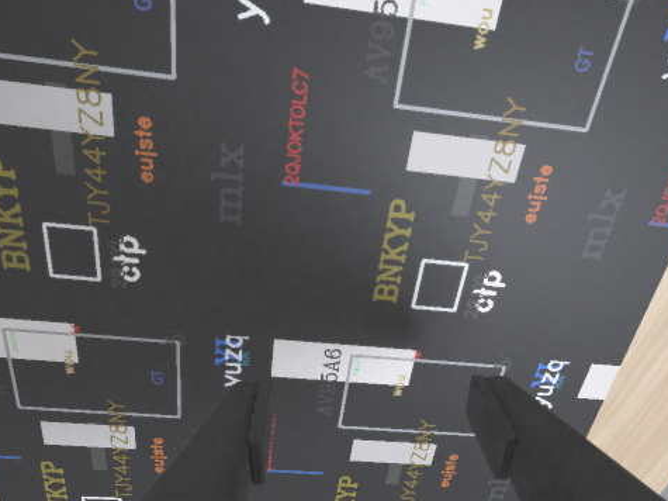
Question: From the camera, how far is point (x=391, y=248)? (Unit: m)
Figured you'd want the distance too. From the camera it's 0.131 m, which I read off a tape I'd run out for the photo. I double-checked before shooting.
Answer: 0.131

